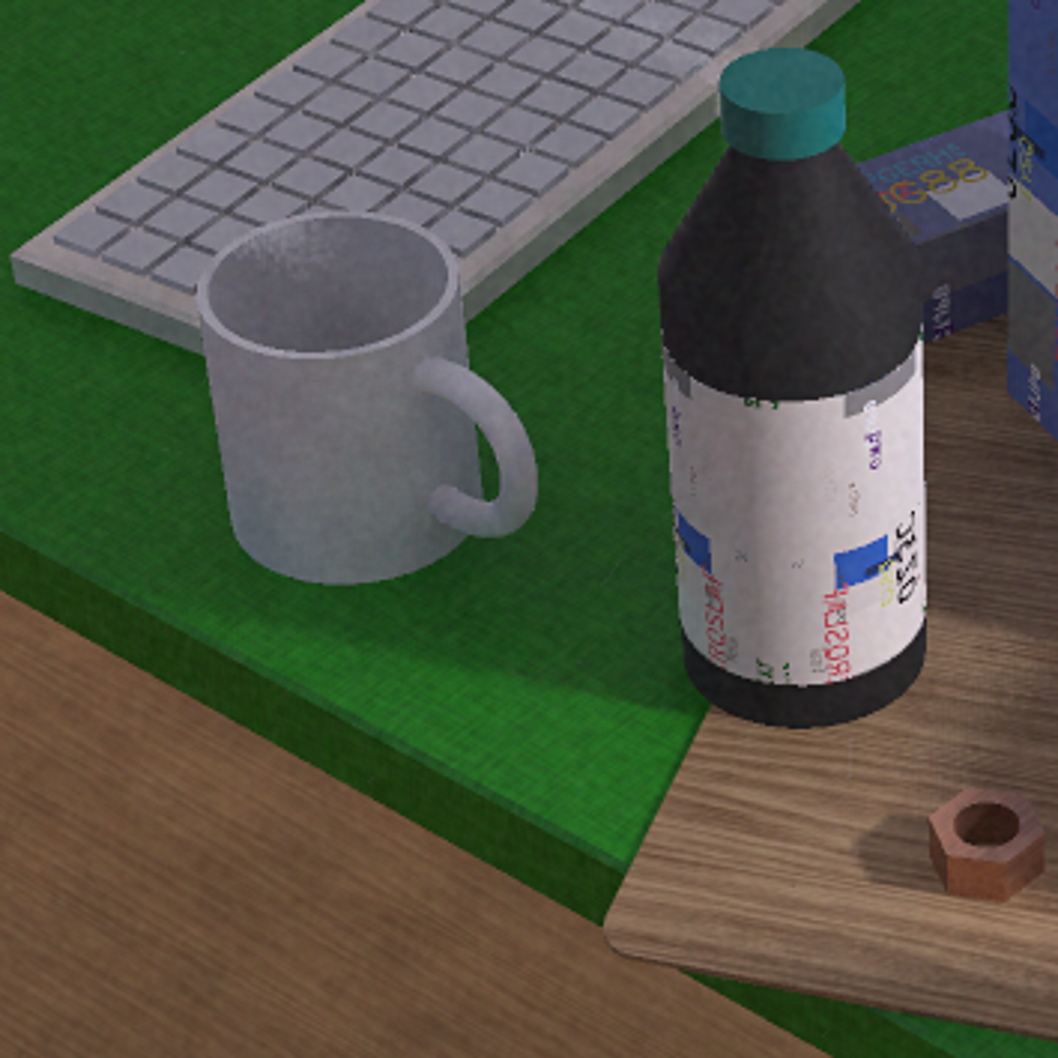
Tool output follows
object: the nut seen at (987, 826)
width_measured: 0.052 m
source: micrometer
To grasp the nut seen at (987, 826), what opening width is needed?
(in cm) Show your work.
True size ≈ 5.2 cm (from the question)
Answer: 5.2 cm
